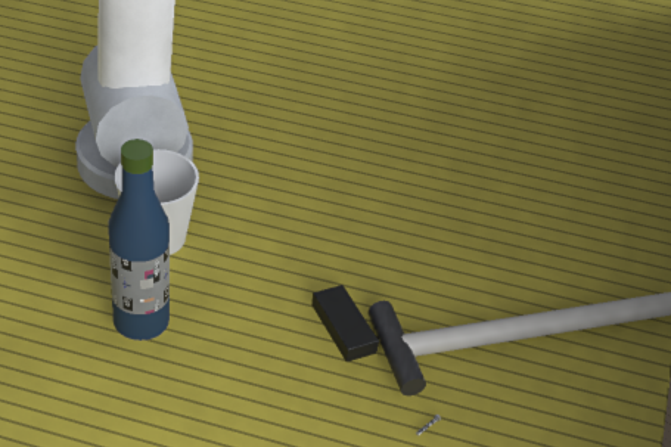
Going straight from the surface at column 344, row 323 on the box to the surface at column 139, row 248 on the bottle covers 24 cm.
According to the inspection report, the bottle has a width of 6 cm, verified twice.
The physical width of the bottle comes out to 6 cm.
